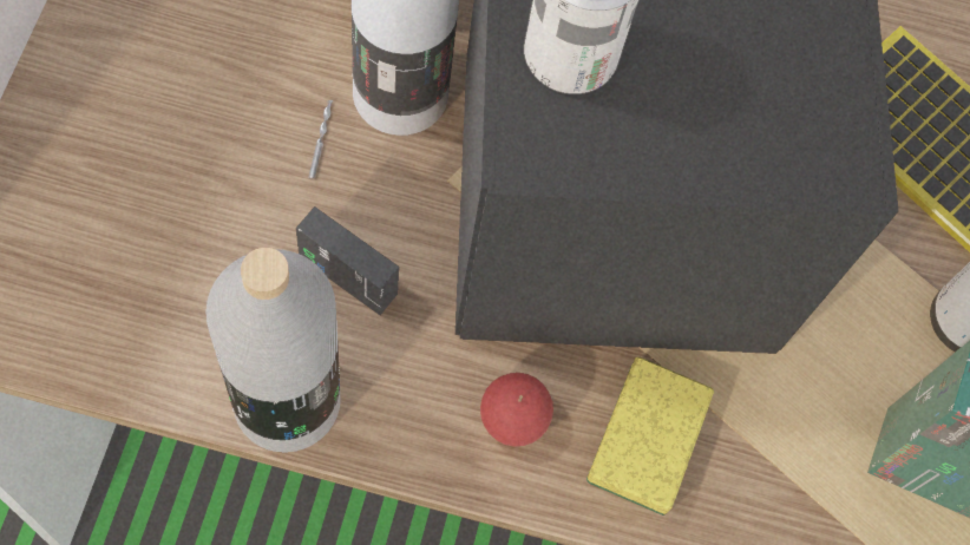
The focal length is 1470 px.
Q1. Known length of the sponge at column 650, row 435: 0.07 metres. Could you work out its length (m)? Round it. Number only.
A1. 0.07

